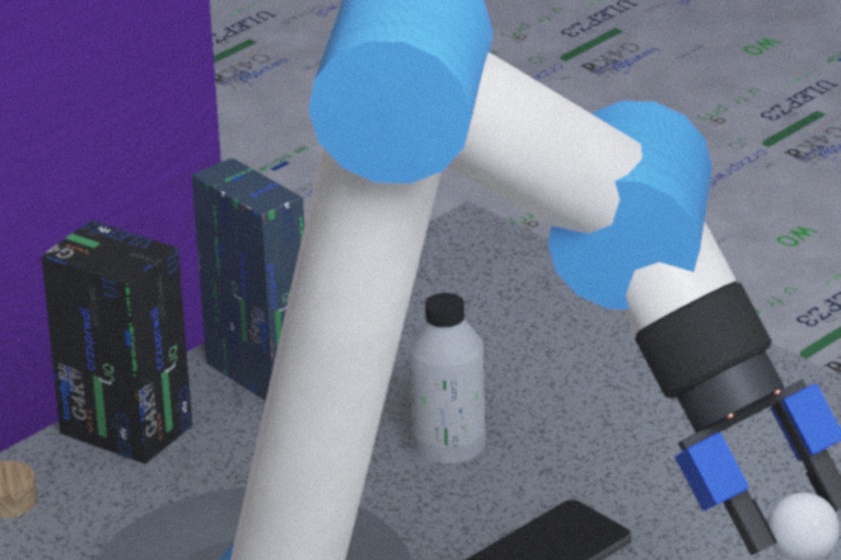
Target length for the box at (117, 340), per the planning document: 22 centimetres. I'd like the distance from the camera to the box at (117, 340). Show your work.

Real span: about 18.3 cm
Opposite edges: (107, 225), (126, 457)
Span in pixels = sqrt((126 - 107)^2 + (457 - 225)^2) = 233 px
Focal length: about 3410 px
Distance = focal length * real span / span in pixels = 3410 * 18.3 / 233 = 267.8 cm
